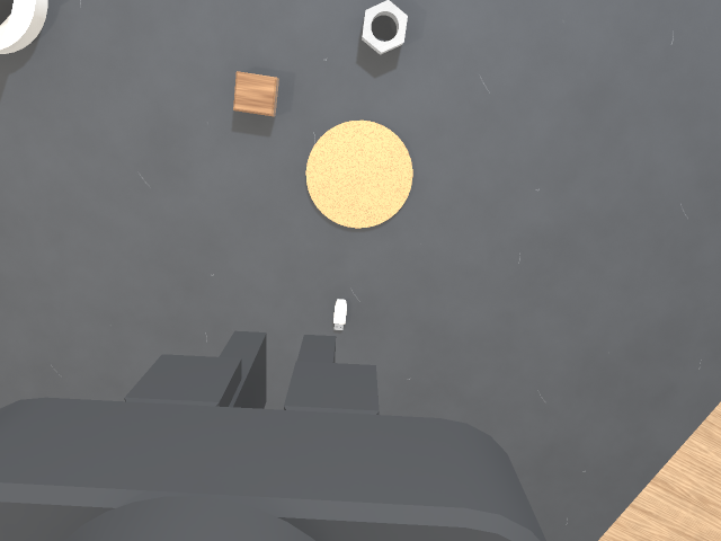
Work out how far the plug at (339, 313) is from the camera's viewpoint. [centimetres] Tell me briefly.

About 47.9 cm from the camera.

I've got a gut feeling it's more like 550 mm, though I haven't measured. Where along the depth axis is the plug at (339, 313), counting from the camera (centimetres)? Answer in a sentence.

I'd estimate 47.9 cm.

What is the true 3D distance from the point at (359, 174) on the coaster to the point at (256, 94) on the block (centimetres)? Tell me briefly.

About 10.4 cm apart.

